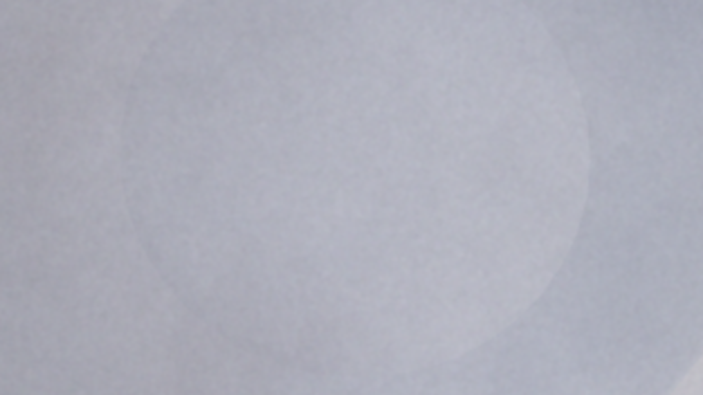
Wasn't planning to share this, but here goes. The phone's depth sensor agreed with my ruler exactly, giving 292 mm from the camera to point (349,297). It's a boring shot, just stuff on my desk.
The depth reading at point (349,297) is 292 mm.
